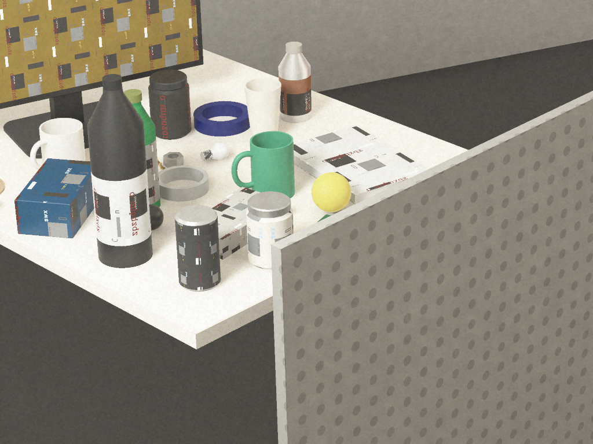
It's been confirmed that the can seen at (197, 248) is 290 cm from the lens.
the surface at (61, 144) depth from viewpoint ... 329 cm
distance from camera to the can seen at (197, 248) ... 290 cm
